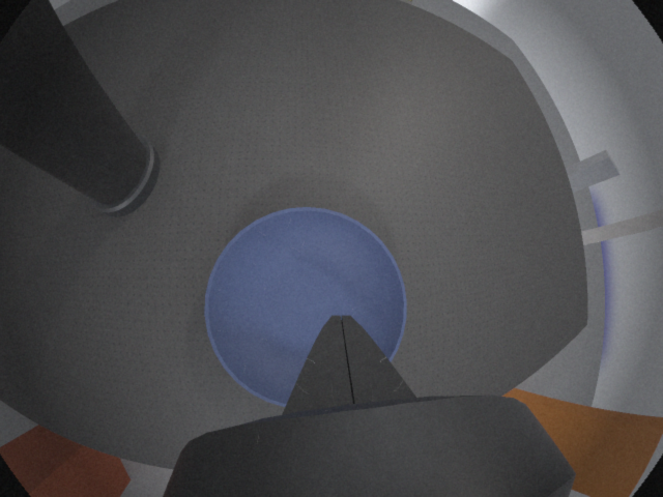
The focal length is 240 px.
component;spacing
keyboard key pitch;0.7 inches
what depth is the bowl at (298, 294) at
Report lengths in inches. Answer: 8.3 inches
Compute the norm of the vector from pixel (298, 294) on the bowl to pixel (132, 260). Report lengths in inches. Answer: 6.6 inches
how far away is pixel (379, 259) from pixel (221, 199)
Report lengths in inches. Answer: 6.2 inches
